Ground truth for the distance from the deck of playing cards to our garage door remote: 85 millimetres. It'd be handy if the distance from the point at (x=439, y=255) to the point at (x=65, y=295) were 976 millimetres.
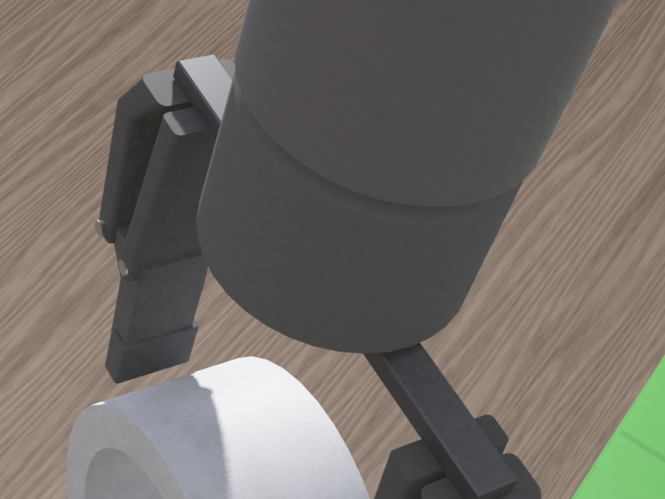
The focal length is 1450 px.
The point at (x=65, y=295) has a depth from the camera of 1461 millimetres.
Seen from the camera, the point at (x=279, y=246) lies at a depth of 286 millimetres.
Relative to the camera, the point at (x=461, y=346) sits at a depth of 1487 millimetres.
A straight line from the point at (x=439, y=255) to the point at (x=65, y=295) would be 1212 millimetres long.
